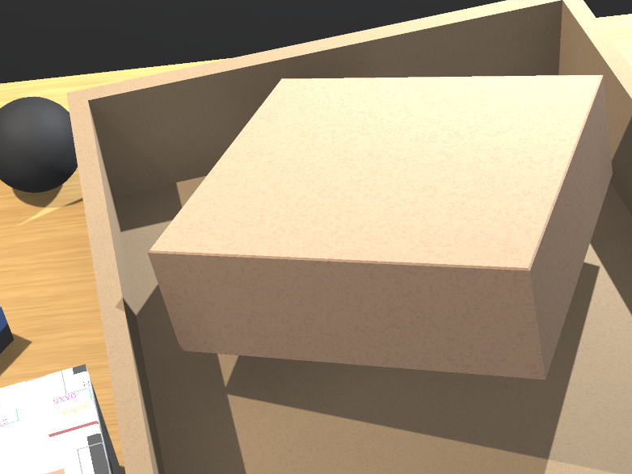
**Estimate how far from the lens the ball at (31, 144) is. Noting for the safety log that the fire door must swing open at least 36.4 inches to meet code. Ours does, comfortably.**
28.6 inches.

